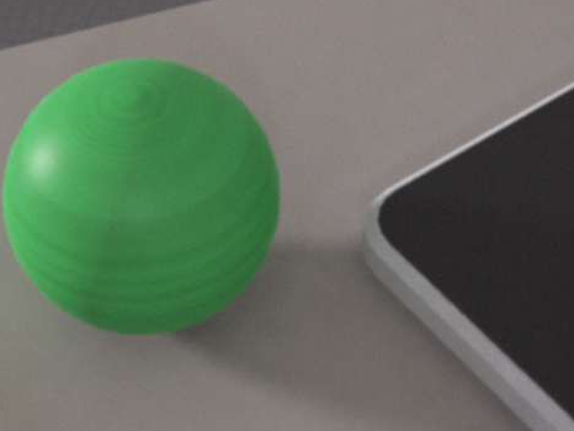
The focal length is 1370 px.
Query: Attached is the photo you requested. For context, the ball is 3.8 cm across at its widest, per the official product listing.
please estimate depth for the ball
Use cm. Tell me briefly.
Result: It's 17.8 cm away.
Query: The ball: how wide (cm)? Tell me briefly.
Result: 3.8 cm, as you mentioned.
